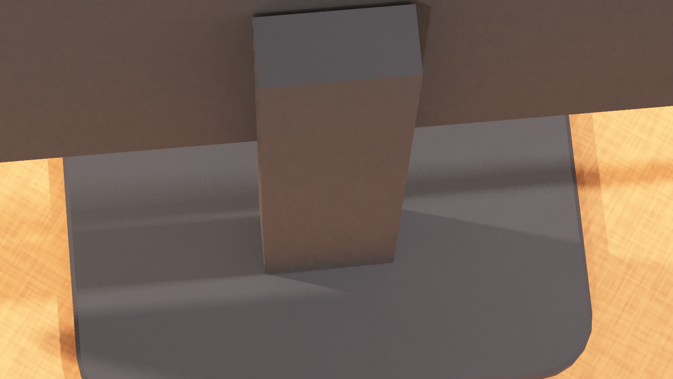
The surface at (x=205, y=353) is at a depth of 1.183 m.
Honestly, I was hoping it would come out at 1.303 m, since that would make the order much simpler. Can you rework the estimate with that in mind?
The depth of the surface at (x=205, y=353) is 1.183 m.
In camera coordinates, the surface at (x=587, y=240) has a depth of 1.209 m.
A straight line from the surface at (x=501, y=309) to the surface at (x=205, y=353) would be 0.127 m long.
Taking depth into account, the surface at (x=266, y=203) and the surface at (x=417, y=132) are 0.149 m apart.
